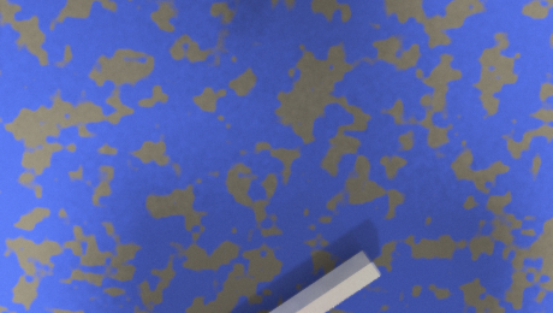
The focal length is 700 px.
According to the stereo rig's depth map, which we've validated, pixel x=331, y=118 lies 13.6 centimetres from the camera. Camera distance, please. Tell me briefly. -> Measured from the camera, pixel x=331, y=118 is 13.6 centimetres away.
